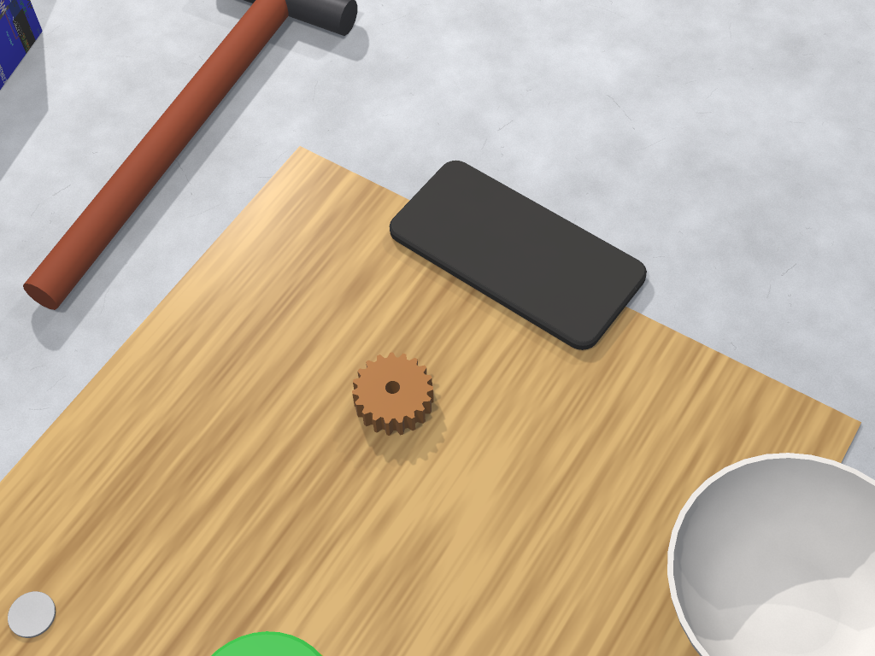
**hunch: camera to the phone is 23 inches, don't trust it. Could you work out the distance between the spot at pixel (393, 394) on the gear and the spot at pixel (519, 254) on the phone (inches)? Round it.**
Approx. 5 inches

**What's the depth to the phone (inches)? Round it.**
Approx. 30 inches

